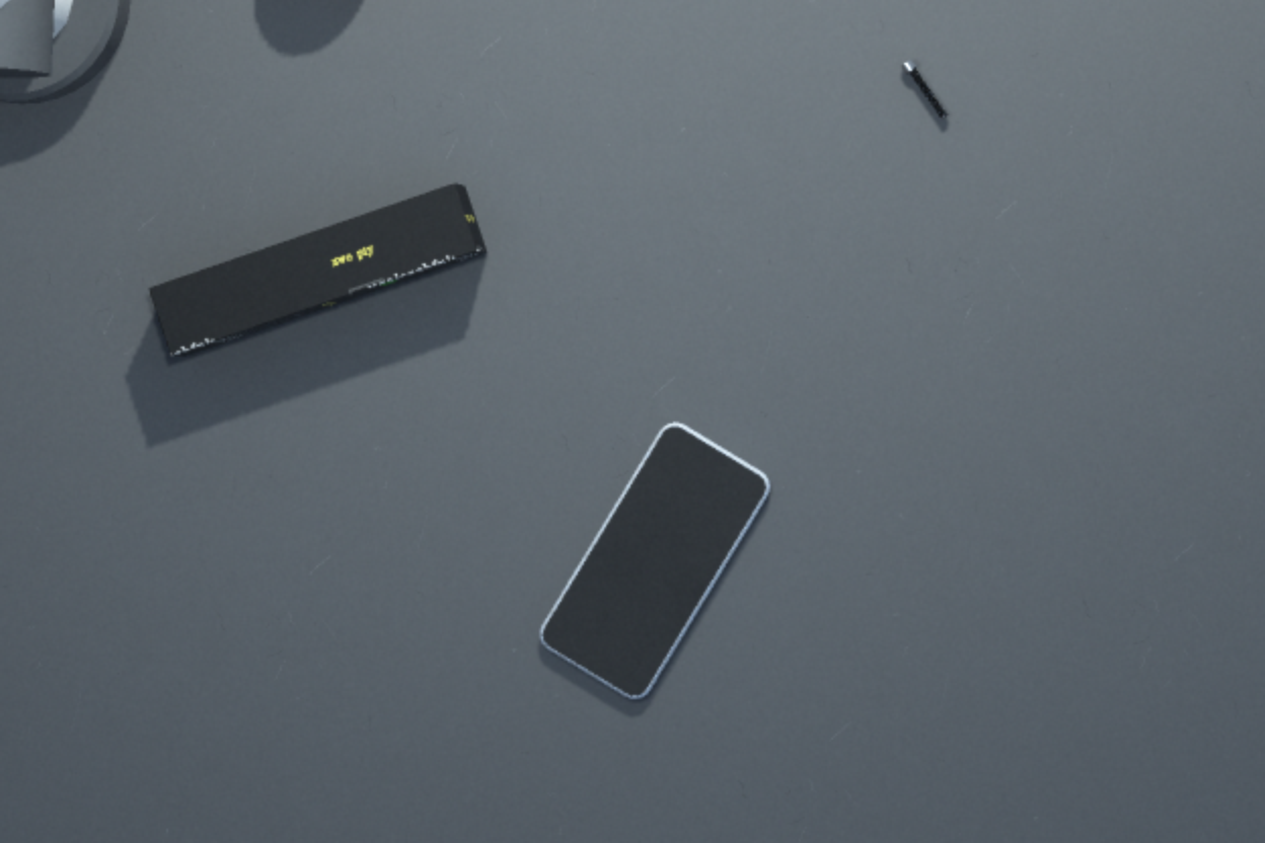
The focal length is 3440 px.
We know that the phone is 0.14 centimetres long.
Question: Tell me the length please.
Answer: 0.14 centimetres can't be right. It looks like about 16 centimetres.

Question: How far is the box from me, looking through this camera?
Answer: 211 centimetres

